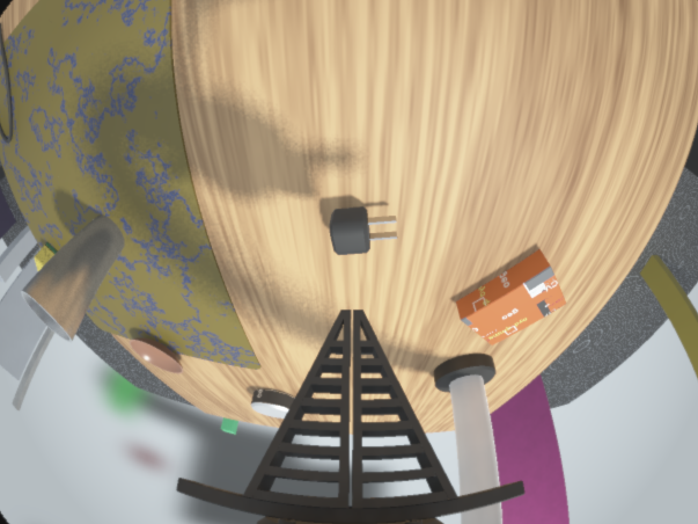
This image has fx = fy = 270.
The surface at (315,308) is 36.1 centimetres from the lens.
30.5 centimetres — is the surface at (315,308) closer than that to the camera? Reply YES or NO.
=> NO
